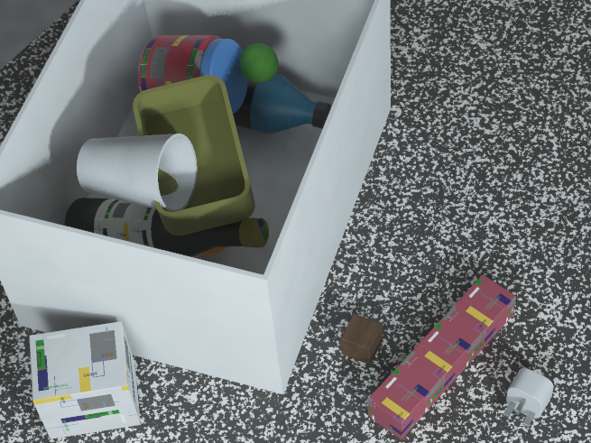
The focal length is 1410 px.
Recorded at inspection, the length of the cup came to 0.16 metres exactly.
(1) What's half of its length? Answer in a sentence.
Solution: That comes to 0.08 metres.
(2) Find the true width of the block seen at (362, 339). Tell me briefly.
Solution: 0.05 metres
